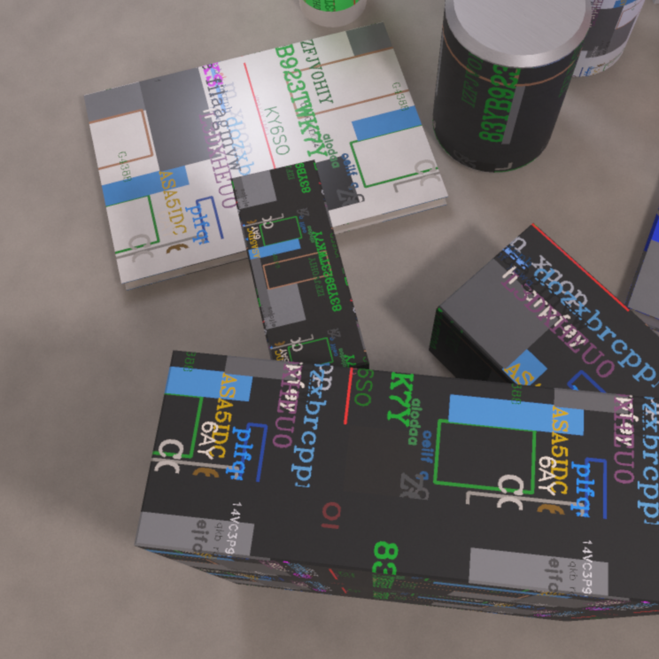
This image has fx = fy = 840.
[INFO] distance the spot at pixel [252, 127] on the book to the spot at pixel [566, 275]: 215 millimetres.
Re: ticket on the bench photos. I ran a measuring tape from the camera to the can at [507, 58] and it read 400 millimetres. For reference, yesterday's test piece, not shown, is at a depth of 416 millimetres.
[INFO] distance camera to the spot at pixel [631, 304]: 451 millimetres.
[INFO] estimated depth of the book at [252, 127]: 506 millimetres.
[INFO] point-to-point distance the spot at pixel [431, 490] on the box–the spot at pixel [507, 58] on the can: 242 millimetres.
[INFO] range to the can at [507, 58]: 400 millimetres.
